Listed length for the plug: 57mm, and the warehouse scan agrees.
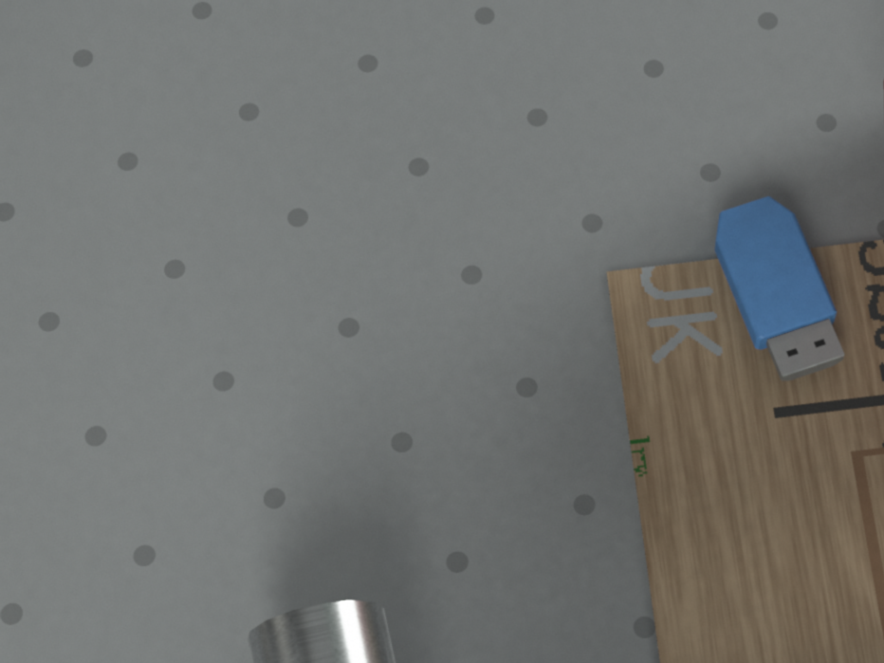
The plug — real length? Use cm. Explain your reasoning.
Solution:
True size = 5.7 cm (from the question)
Answer: 5.7 cm
